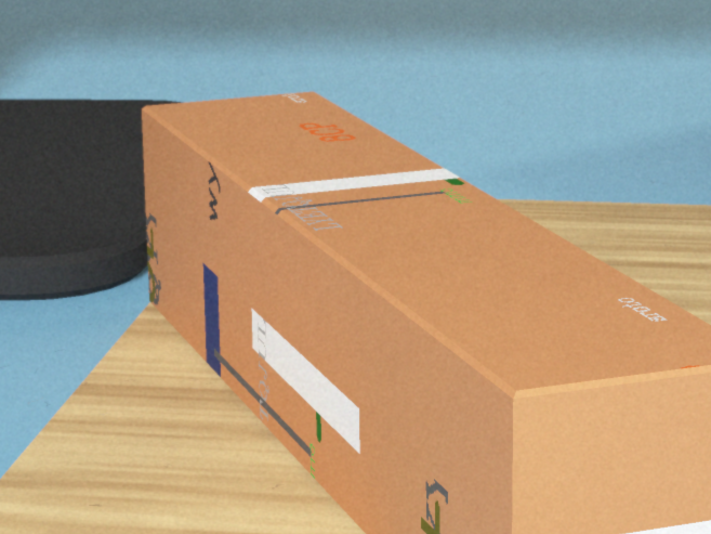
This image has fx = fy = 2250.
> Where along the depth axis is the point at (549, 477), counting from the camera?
The distance between the lens and the point at (549, 477) is 30.3 centimetres.
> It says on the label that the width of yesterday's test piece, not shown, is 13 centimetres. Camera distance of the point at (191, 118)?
The point at (191, 118) is at a depth of 46.3 centimetres.
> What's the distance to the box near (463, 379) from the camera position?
The distance between the lens and the box near (463, 379) is 31.5 centimetres.
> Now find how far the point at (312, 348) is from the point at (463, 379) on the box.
Going straight from the point at (463, 379) on the box to the point at (312, 348) covers 6.9 centimetres.
